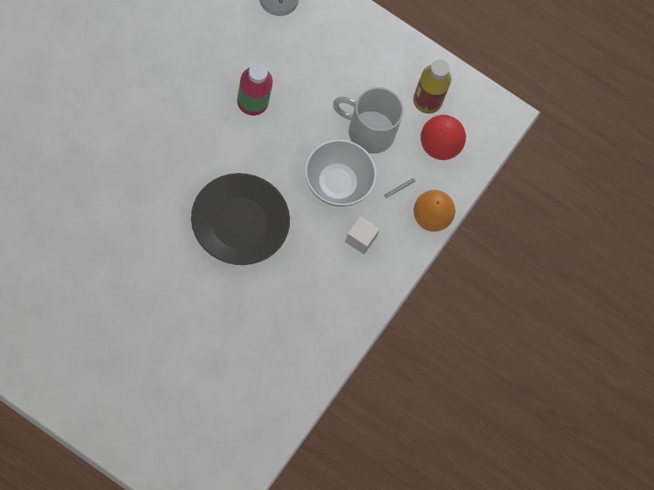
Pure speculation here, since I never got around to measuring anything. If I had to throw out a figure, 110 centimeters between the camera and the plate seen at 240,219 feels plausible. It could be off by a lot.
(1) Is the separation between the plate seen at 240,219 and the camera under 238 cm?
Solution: No
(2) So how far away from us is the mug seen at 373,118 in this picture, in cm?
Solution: 320 cm
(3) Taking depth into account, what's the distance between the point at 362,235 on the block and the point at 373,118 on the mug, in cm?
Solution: 23 cm
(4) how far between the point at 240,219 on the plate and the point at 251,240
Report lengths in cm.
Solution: 4 cm
